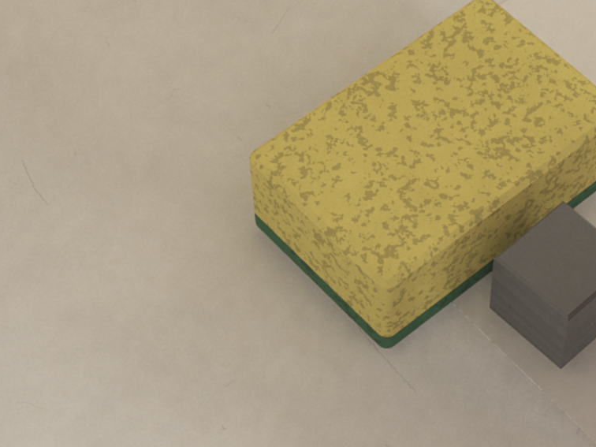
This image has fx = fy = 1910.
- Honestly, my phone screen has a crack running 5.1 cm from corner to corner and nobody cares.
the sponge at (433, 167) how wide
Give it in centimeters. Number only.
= 7.2
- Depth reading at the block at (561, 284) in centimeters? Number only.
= 57.7
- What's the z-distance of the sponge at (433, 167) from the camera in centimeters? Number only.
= 59.3
